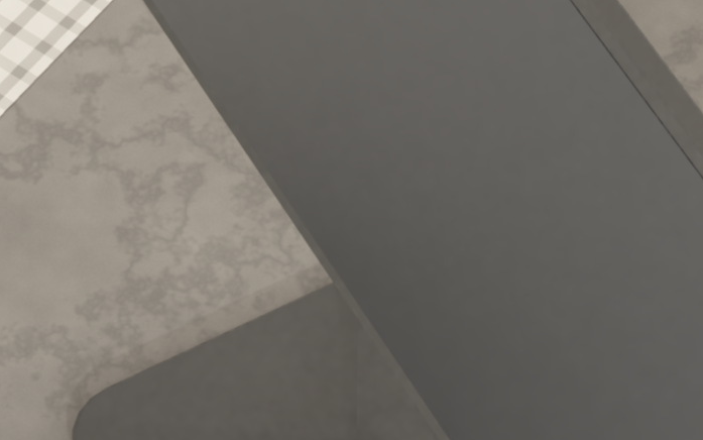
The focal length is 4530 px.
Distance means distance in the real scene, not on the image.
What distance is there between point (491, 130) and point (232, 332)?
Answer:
Estimated: 0.39 metres.
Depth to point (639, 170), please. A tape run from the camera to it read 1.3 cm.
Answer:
Roughly 1.3 metres. The 1.3 cm figure must have the wrong number or unit.
